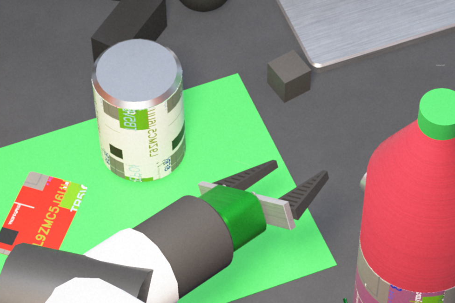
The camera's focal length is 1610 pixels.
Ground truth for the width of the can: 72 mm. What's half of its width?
Going by the figure you gave, it's 36 mm.
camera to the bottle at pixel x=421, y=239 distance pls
1072 mm from the camera.
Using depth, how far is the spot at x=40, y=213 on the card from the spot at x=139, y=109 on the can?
I get 140 mm.
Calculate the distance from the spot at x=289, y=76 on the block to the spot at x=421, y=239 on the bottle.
364 mm
